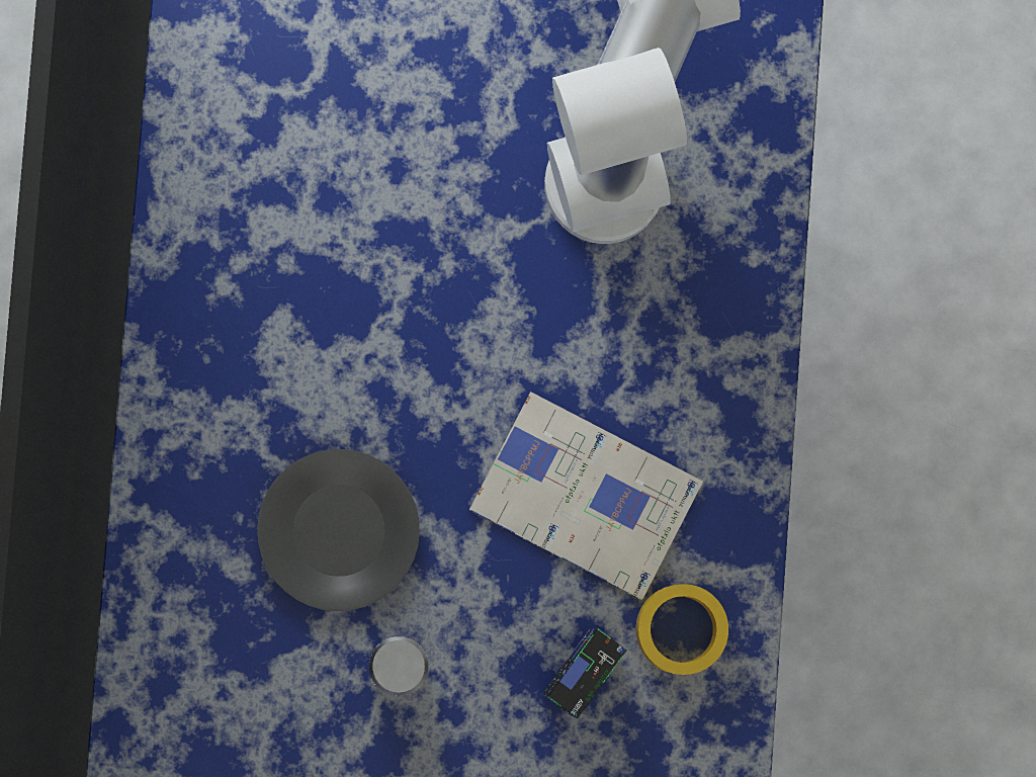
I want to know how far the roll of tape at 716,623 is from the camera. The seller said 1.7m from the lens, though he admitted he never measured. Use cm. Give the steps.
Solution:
Actual size ≈ 10.4 cm
Edges: (650, 597), (714, 661)
Apparent size = sqrt((714 - 650)^2 + (661 - 597)^2) = 91 px
Focal length ≈ 3220 px
Distance from the camera = focal length * actual size / apparent size = 3220 * 10.4 / 91 = 368.0 cm
